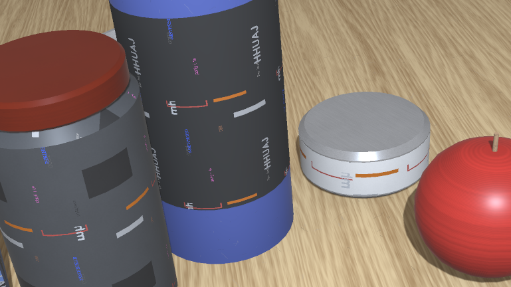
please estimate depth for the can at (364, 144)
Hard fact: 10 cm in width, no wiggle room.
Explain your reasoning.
Real size = 10.0 cm (your figure)
Endpoints: (300, 144), (429, 144)
Size in the image = 429 - 300 = 129 px
Focal length: about 770 px
Distance = focal length * real size / size in the image = 770 * 10.0 / 129 = 59.7 cm
